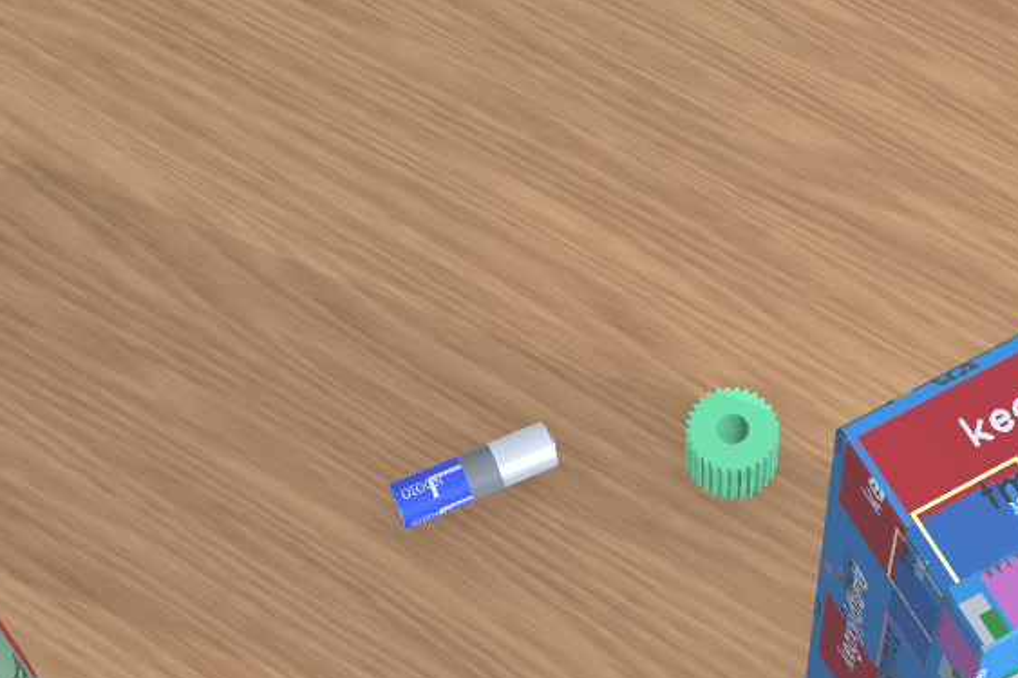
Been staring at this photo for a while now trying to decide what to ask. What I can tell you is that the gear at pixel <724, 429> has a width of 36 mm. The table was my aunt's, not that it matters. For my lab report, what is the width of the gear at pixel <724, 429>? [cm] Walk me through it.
True size ≈ 3.6 cm (given)
There's nothing to calculate: the width is 3.6 cm.
